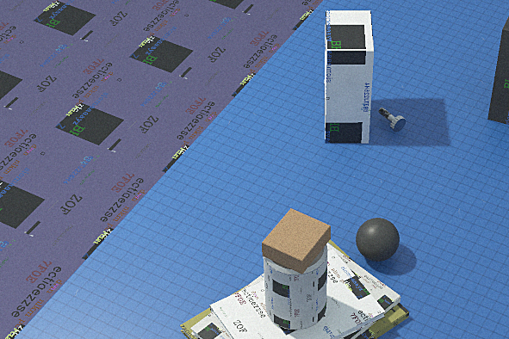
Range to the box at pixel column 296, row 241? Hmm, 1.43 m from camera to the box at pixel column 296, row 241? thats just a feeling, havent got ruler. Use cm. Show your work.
True size: about 5.8 cm
Opposite edges: (276, 225), (315, 256)
Size in the image = sqrt((315 - 276)^2 + (256 - 225)^2) = 50 px
Focal length: about 1100 px
Distance = focal length * true size / size in the image = 1100 * 5.8 / 50 = 127.6 cm
